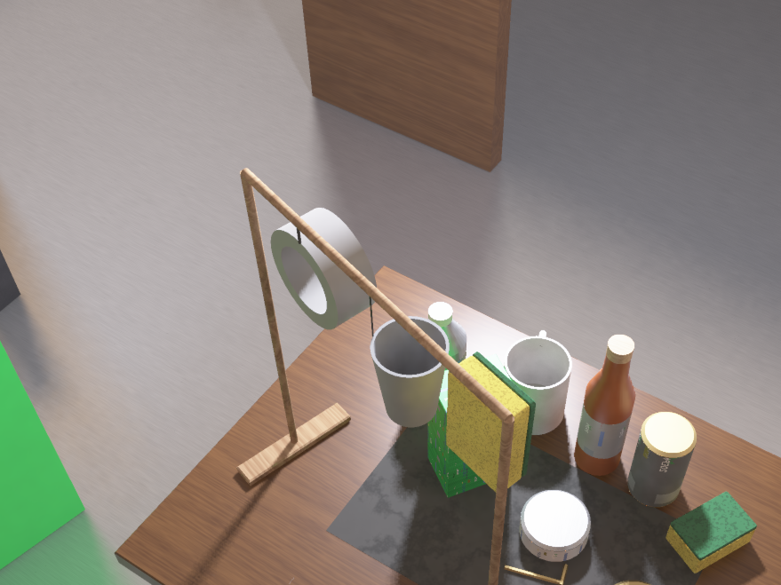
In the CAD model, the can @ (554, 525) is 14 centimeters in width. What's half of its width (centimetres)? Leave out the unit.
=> 7
